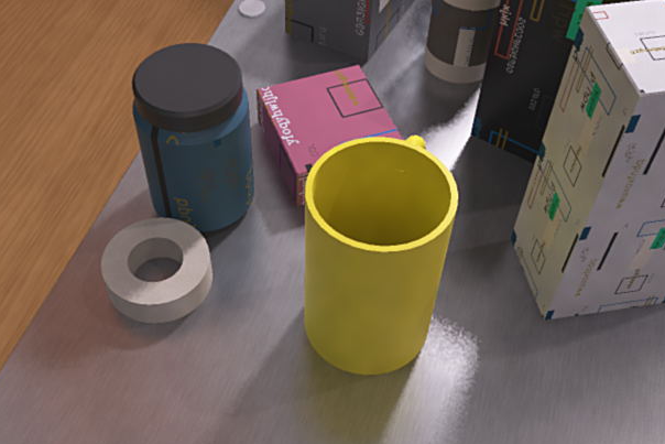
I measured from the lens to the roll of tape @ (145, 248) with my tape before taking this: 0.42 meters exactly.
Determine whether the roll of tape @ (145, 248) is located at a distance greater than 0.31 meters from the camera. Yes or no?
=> Yes
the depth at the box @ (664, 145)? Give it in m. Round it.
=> 0.31 meters
